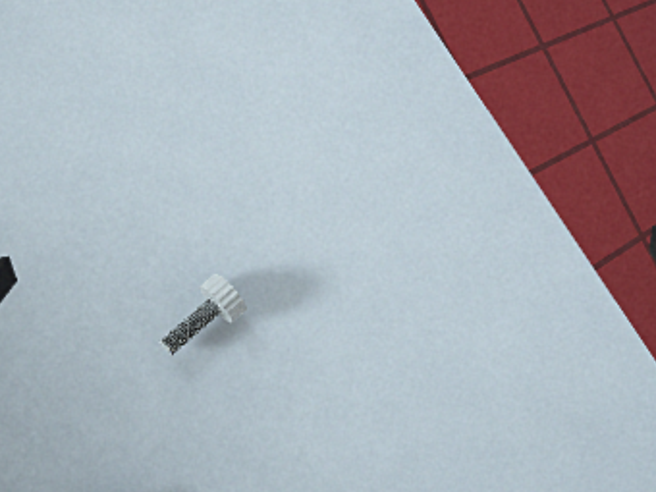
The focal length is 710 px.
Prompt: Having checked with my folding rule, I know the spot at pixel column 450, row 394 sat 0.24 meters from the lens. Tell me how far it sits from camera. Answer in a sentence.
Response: The depth of the spot at pixel column 450, row 394 is 0.24 meters.

